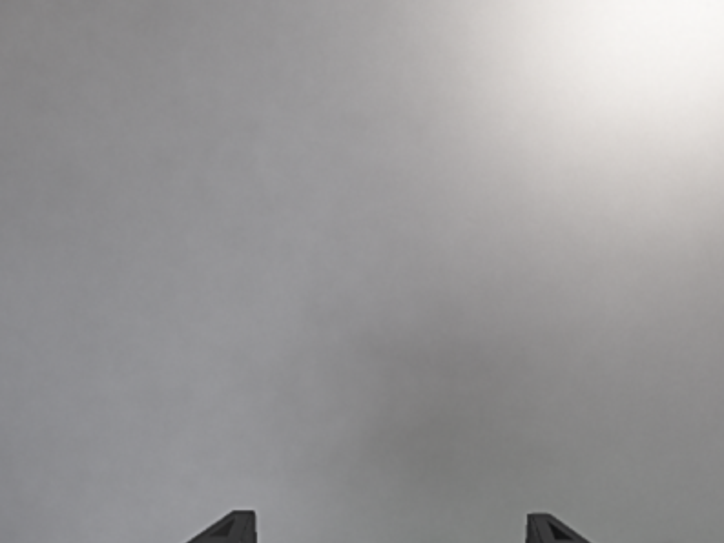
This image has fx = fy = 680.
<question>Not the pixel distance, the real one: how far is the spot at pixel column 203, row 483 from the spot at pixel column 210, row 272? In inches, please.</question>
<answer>~3.2 inches.</answer>
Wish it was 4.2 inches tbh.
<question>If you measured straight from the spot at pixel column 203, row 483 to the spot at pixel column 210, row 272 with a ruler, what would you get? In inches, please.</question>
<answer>~3.2 inches.</answer>
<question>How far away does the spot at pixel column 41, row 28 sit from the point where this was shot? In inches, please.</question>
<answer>~10.1 inches.</answer>
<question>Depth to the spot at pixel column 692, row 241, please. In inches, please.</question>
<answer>~9.3 inches.</answer>
